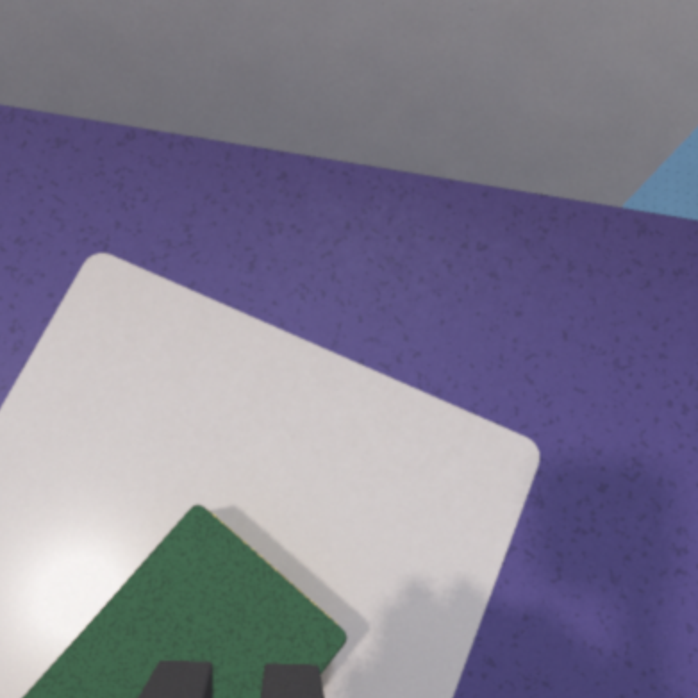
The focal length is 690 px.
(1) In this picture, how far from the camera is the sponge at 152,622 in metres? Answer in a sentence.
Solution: I'd estimate 0.225 m.
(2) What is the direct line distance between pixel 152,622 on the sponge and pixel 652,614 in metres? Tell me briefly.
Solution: approx 0.193 m
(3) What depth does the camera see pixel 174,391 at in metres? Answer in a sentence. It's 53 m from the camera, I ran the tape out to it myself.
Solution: Roughly 0.282 m. The 53 m figure must have the wrong number or unit.
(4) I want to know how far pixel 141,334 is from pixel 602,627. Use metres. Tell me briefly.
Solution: About 0.221 m apart.
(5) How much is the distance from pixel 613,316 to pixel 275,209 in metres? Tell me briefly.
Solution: Roughly 0.156 m.
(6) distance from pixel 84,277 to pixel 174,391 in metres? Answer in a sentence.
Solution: They're about 0.065 m apart.
